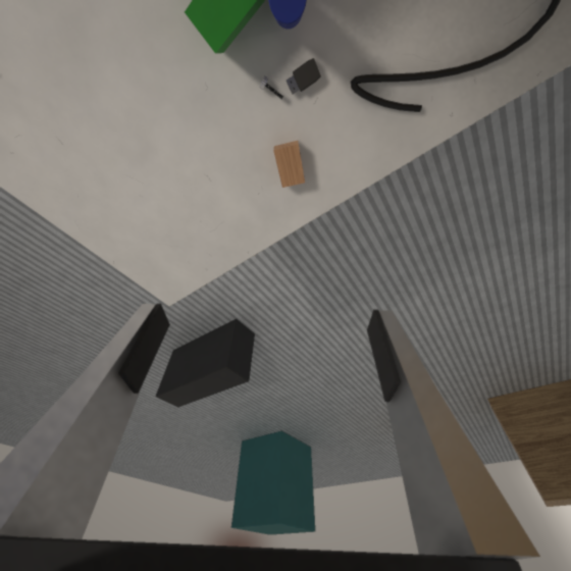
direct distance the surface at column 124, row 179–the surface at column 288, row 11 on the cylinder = 27.4 cm
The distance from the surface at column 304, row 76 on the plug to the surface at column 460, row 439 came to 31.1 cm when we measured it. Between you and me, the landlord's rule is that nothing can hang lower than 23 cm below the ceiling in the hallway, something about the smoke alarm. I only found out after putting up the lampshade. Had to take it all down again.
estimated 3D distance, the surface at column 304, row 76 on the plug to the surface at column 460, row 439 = 31.1 cm
